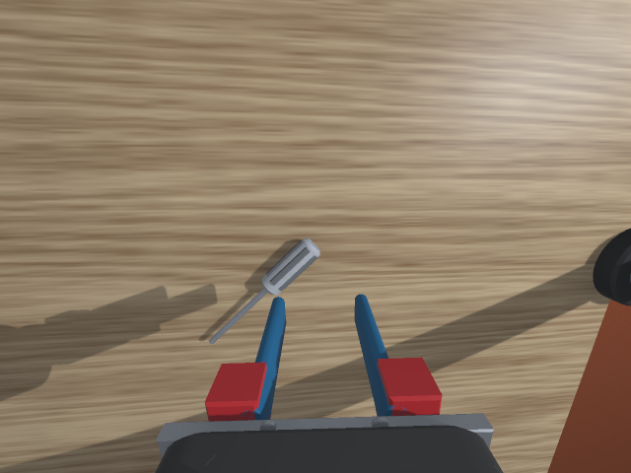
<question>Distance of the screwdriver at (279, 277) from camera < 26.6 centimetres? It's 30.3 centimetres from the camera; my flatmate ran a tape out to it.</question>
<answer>No</answer>
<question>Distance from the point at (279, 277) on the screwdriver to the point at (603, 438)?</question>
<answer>Straight line: 303.7 centimetres.</answer>
